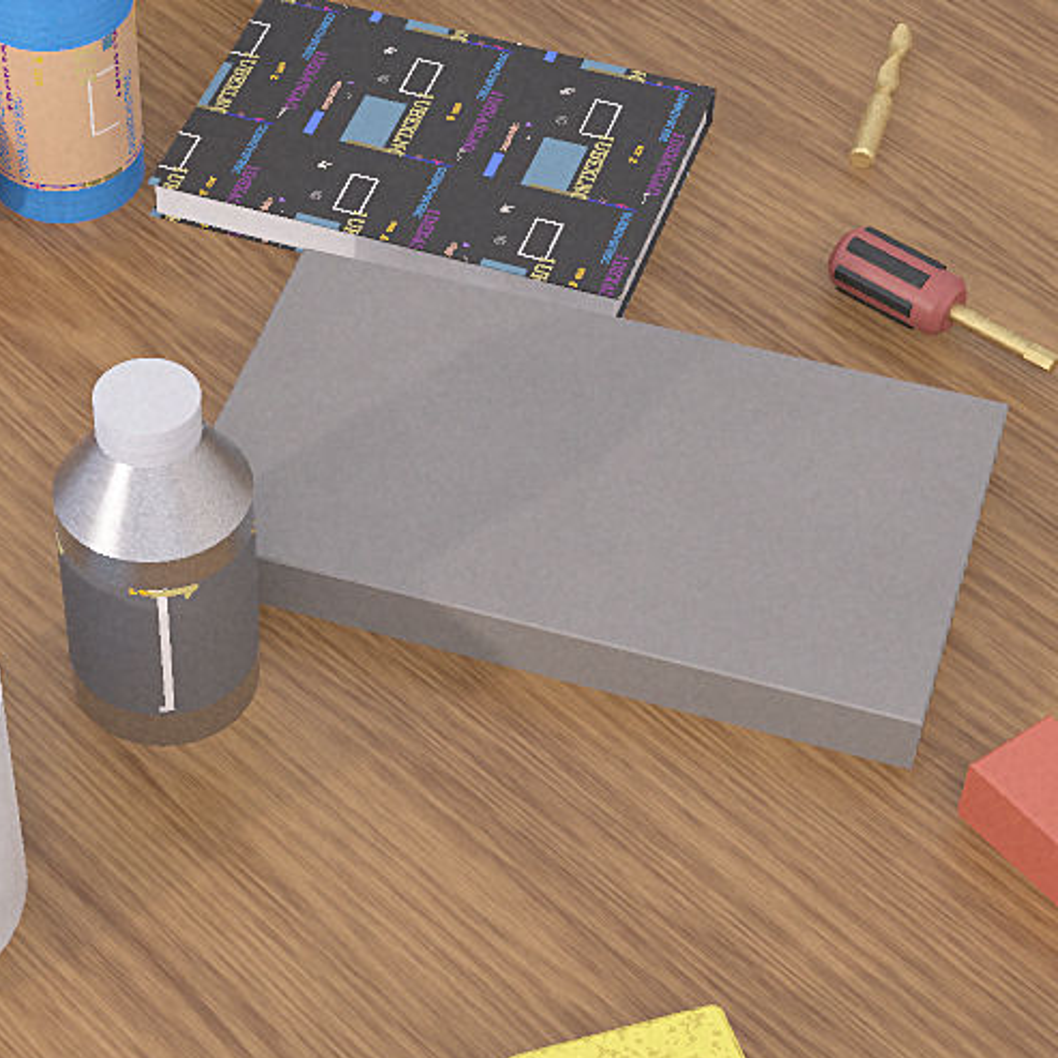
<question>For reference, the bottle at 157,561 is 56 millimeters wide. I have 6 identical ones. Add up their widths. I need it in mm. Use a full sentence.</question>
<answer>It works out to 336 mm.</answer>
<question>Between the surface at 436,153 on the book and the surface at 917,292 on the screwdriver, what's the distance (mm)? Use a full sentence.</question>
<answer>The vector from the surface at 436,153 on the book to the surface at 917,292 on the screwdriver has a length of 173 mm.</answer>
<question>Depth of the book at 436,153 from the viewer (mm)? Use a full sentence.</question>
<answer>Measured from the camera, the book at 436,153 is 1015 mm away.</answer>
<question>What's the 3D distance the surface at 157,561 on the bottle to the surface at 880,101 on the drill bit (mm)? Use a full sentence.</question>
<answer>The surface at 157,561 on the bottle and the surface at 880,101 on the drill bit are 381 mm apart.</answer>
